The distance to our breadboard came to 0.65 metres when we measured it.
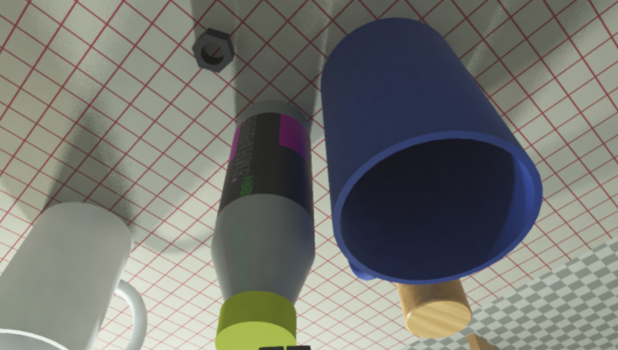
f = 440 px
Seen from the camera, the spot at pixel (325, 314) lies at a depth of 0.4 metres.
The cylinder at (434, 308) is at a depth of 0.27 metres.
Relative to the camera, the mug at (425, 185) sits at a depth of 0.24 metres.
